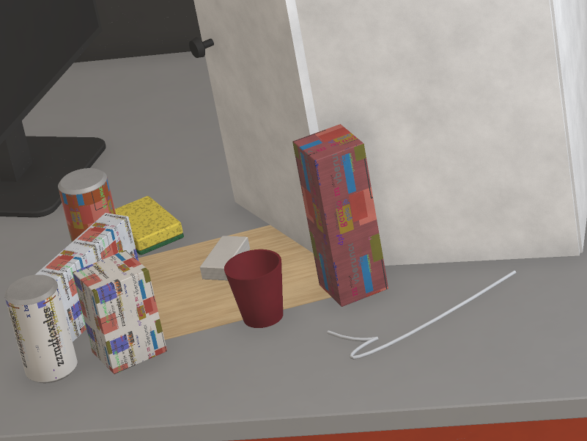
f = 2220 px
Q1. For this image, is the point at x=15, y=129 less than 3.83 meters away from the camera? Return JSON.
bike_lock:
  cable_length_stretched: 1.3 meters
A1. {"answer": true}

